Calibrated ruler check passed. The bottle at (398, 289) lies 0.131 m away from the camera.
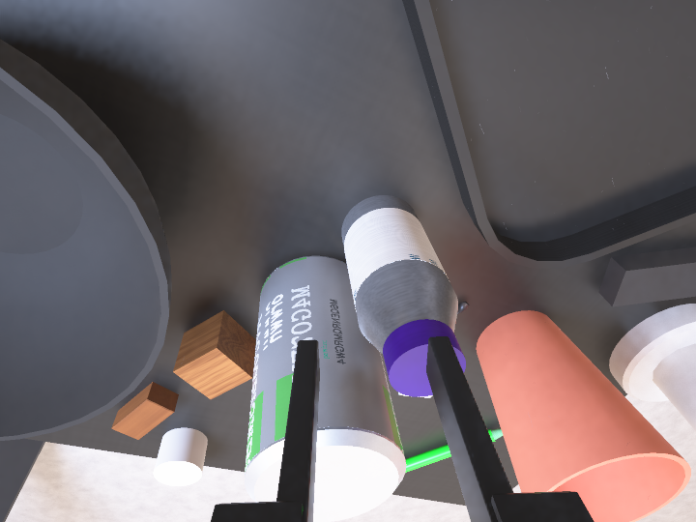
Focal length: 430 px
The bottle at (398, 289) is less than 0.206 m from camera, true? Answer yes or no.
yes
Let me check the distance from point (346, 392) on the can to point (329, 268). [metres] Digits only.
0.064
